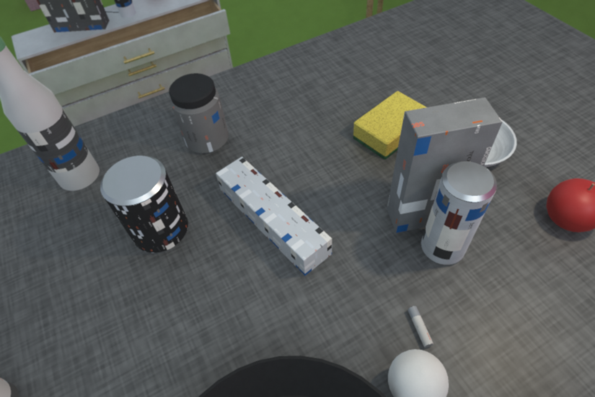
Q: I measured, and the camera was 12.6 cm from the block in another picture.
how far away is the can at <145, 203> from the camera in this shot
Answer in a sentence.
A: The camera depth at the can at <145, 203> is 48.2 cm.
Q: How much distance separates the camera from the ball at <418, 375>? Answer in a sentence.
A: The camera sees the ball at <418, 375> at a depth of 40 cm.
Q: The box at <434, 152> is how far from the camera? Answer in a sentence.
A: Seen from the camera, the box at <434, 152> lies at a depth of 44.7 cm.
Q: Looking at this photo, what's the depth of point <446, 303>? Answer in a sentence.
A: The distance between the lens and point <446, 303> is 49.9 cm.
